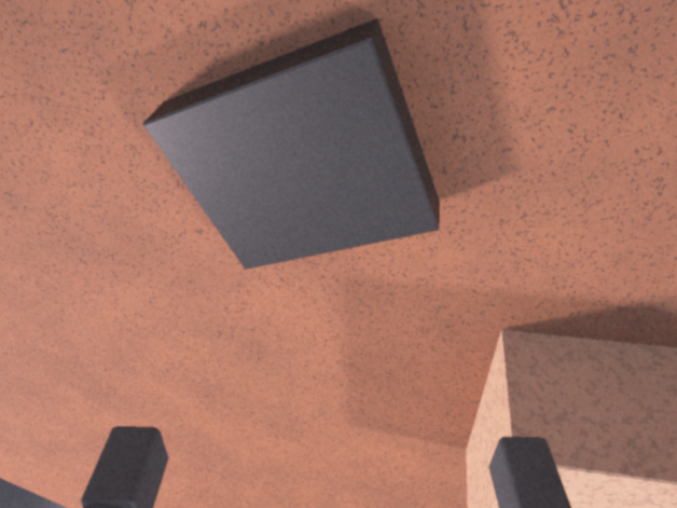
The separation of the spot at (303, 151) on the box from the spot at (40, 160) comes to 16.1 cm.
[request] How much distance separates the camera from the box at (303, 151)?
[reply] 20.7 cm
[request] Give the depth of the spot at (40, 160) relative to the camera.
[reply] 26.8 cm
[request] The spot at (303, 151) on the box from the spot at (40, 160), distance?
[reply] 16.1 cm
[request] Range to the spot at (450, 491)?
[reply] 46.1 cm
